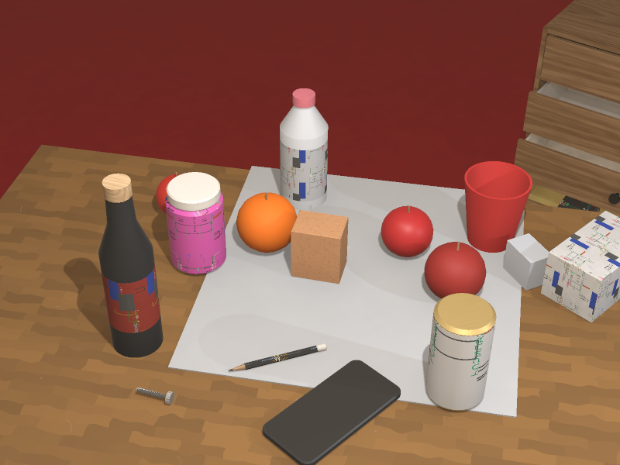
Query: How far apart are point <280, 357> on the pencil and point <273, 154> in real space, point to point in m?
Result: 2.059 meters
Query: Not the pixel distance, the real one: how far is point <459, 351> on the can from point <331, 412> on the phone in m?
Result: 0.159 meters
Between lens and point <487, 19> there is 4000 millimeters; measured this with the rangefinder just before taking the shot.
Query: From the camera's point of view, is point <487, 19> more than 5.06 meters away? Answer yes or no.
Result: No
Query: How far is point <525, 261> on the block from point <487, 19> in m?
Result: 2.883 meters
